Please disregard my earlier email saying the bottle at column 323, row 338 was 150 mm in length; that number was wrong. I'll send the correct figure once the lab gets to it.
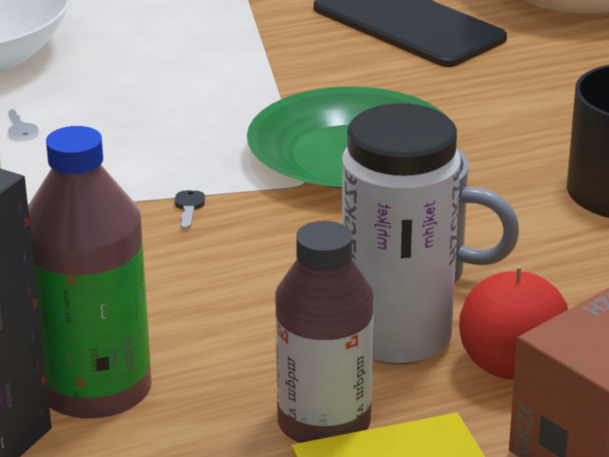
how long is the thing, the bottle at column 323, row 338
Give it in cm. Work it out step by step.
Depth: about 96.7 cm
Endpoints: (324, 221), (324, 438)
Apparent size = 438 - 221 = 217 px
Focal length: about 1780 px
Real size = depth * apparent size / focal length = 96.7 * 217 / 1780 = 11.8 cm
